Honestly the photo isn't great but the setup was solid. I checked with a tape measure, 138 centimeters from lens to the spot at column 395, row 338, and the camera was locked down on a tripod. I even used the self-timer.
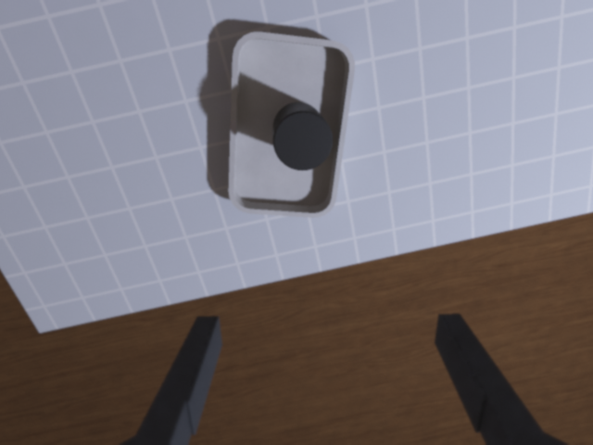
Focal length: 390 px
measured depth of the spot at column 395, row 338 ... 138 centimeters
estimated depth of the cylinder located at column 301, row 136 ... 26.4 centimeters
